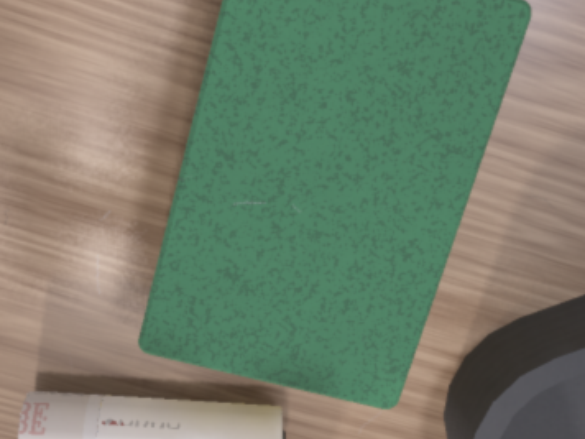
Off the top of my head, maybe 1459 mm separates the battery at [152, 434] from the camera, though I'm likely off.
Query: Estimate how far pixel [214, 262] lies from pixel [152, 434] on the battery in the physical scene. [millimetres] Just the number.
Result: 58
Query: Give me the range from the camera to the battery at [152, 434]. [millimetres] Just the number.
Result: 207
